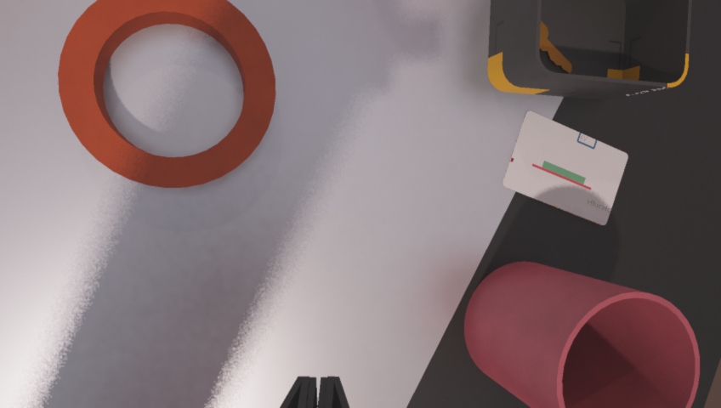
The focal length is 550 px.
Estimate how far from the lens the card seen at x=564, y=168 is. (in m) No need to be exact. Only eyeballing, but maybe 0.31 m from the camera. 0.38 m
